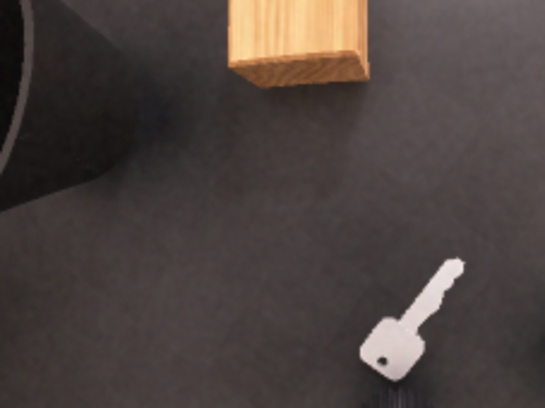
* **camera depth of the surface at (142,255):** 20.1 centimeters.
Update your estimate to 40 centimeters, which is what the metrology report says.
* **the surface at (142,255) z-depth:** 40 centimeters.
